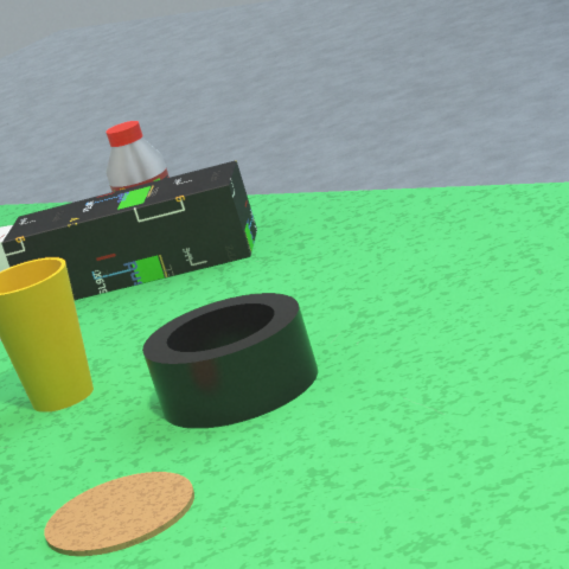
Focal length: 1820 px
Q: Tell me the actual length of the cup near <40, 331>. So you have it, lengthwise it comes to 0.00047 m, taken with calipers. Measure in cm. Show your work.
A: 0.00047 m can't be right, so I'll go by the picture.
Distance from the camera: about 132.3 cm
Opposite edges: (16, 265), (79, 401)
Size in the image = sqrt((79 - 16)^2 + (401 - 265)^2) = 150 px
Real size = distance from the camera * size in the image / focal length = 132.3 * 150 / 1820 = 10.9 cm
